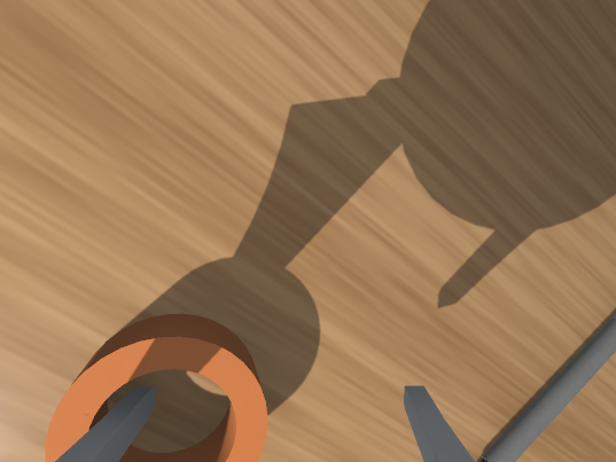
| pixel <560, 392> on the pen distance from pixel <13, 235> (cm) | 18 |
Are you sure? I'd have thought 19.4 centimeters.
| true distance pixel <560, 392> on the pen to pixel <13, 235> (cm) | 18 |
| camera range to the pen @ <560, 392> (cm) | 13.6 |
